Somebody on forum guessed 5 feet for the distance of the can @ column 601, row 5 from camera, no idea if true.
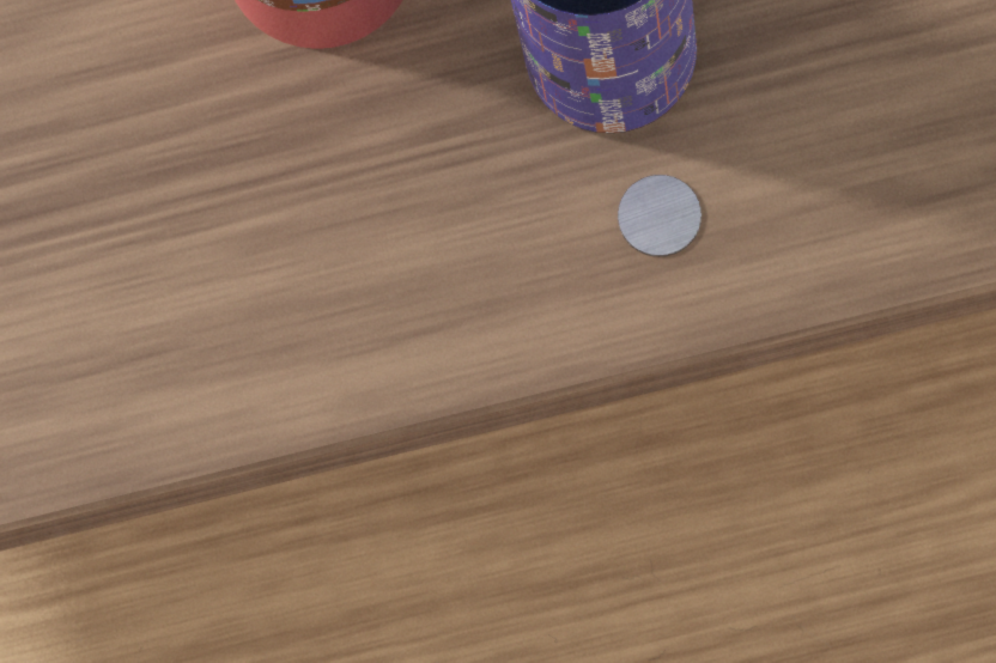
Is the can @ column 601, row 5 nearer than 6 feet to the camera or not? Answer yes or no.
Yes
